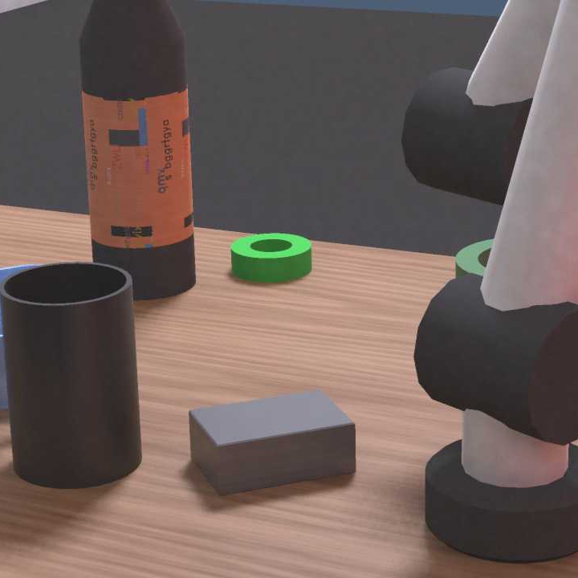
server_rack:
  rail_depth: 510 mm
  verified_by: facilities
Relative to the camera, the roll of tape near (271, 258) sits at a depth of 1342 mm.
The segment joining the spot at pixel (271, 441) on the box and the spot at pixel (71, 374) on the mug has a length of 117 mm.
